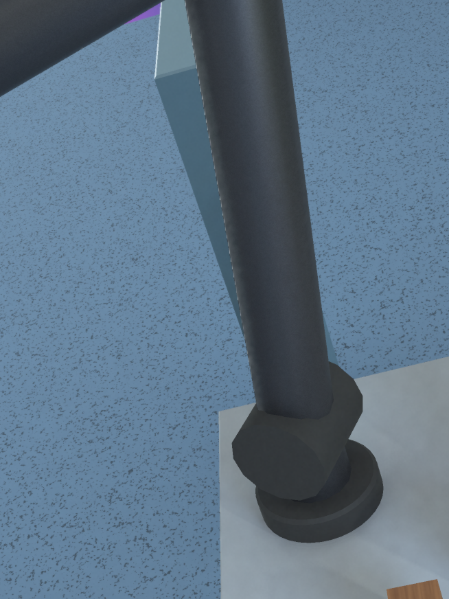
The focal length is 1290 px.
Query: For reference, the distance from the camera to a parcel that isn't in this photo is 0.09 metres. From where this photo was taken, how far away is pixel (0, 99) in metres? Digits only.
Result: 5.31
